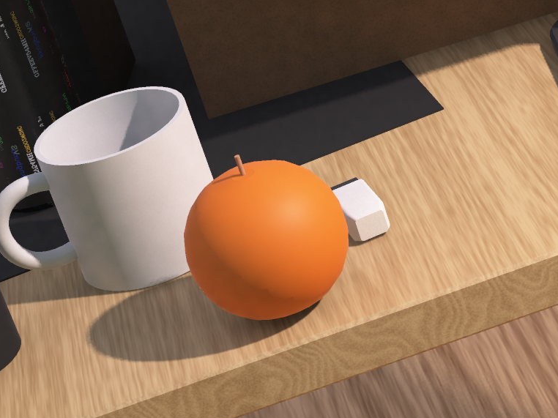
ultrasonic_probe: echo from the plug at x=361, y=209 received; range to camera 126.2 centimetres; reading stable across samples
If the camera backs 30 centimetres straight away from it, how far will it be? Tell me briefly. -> It works out to 156.2 centimetres.
